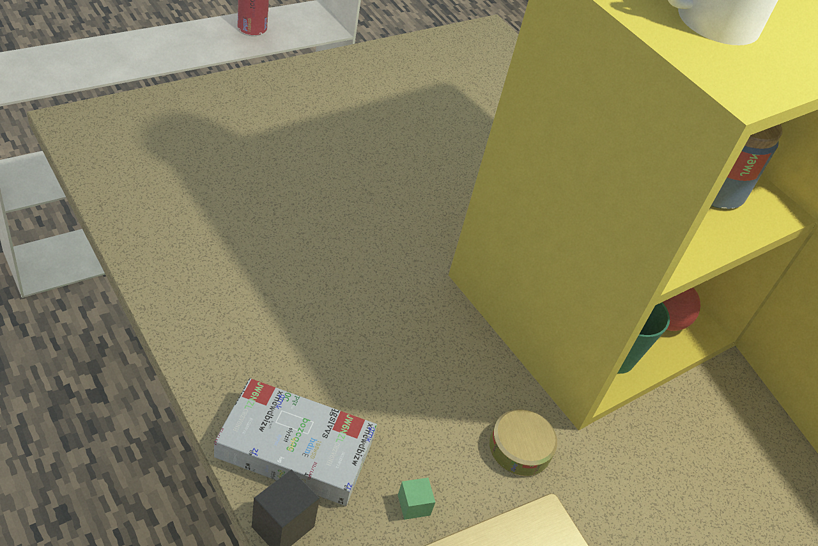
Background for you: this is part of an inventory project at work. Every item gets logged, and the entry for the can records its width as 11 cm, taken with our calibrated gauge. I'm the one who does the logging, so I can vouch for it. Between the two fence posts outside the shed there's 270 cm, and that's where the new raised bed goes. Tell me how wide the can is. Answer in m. 0.11 meters
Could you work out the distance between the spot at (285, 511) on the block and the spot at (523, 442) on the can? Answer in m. 0.439 meters
